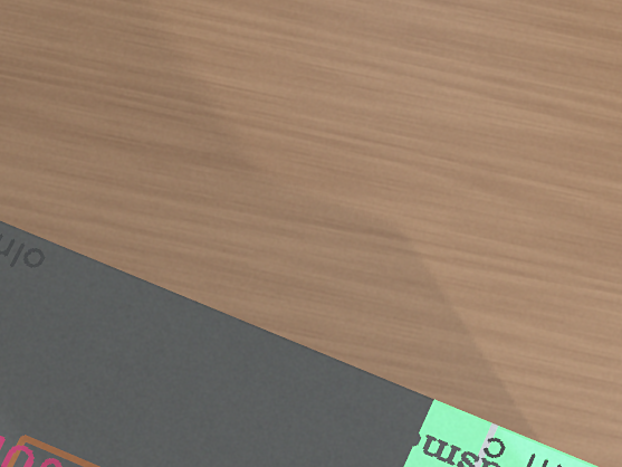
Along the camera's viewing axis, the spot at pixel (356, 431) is 20.9 in out.
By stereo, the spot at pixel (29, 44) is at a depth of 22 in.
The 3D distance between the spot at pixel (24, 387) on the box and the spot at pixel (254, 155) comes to 3.2 in.
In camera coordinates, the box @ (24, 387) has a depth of 19.3 in.
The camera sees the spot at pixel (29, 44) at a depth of 22 in.
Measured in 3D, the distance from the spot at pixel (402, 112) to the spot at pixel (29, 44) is 2.8 in.
